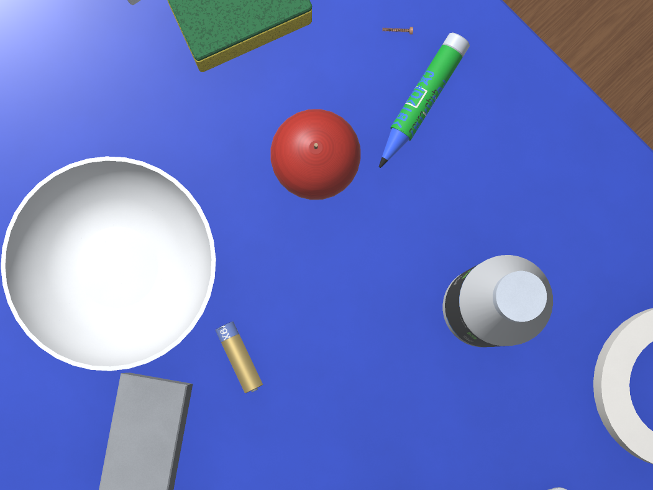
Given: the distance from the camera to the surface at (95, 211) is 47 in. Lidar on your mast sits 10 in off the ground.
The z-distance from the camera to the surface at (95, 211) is 47 in.
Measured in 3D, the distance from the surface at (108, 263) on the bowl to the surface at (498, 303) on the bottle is 16.1 in.
